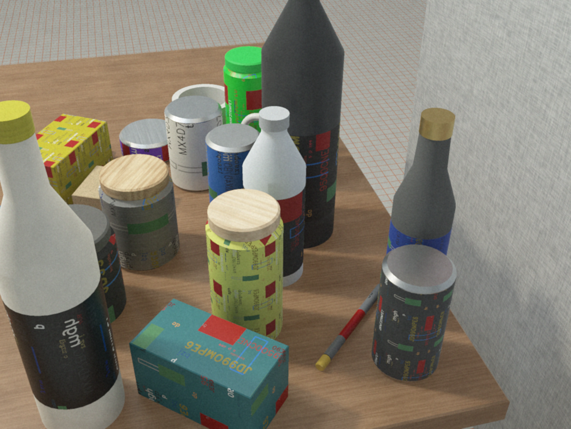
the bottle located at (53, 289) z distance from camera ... 19.3 inches
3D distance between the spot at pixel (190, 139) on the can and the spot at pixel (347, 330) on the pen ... 12.9 inches
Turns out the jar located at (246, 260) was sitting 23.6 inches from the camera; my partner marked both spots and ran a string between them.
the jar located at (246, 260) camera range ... 23.6 inches
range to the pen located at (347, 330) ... 26.9 inches
